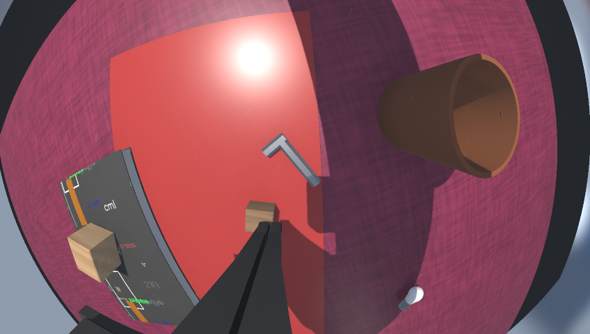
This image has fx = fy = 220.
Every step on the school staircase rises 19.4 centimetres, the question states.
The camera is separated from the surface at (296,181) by 17.4 centimetres.
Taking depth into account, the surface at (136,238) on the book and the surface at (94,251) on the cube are 5.1 centimetres apart.
